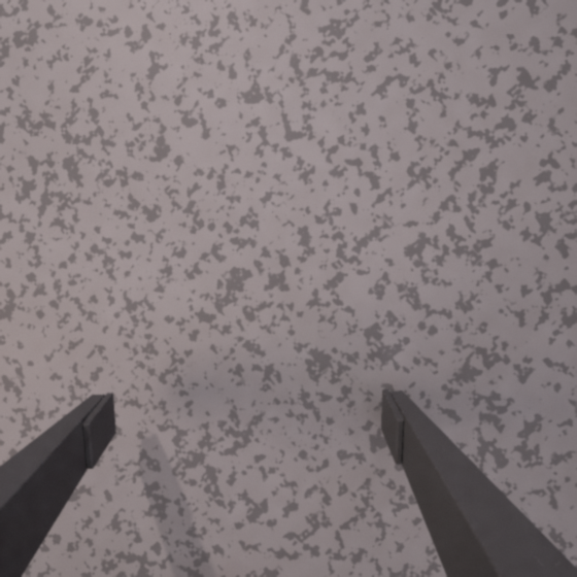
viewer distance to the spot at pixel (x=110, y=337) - 18.3 centimetres.
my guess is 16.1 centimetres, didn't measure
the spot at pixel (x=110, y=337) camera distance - 18.3 centimetres.
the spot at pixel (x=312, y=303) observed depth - 17.3 centimetres.
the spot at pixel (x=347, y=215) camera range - 17.1 centimetres.
